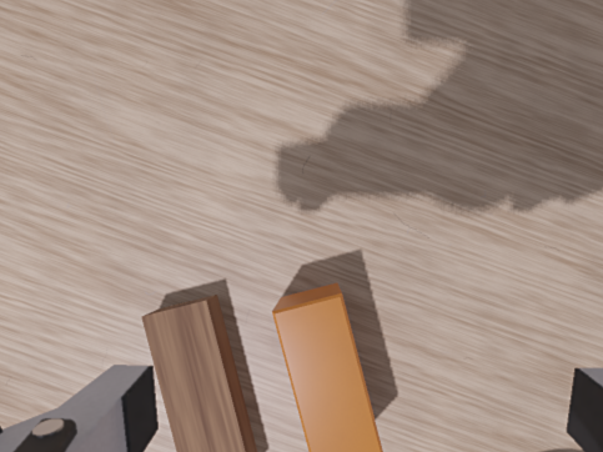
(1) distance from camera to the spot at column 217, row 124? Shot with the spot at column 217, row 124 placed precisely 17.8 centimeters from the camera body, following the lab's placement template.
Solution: 17.8 centimeters
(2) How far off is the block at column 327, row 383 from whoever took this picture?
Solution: 13.7 centimeters
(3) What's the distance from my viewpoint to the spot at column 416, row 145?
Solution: 17.4 centimeters
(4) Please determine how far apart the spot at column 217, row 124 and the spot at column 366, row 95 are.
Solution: 6.8 centimeters
